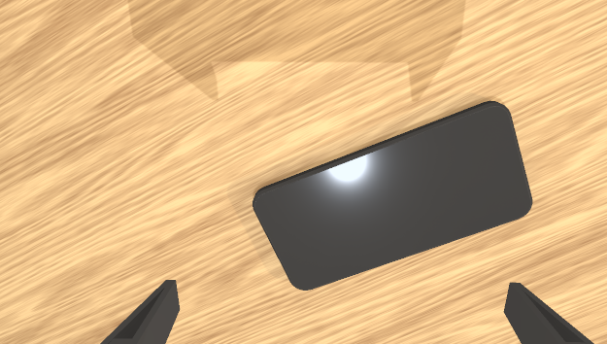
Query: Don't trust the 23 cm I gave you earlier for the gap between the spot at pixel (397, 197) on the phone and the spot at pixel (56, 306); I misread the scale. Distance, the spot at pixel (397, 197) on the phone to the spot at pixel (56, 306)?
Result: 24.3 cm
